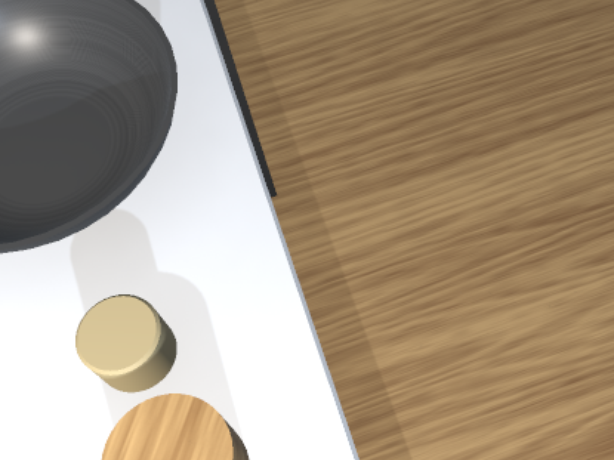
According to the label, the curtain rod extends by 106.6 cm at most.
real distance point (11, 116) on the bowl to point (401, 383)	69.3 cm
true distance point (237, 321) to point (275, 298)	2.1 cm
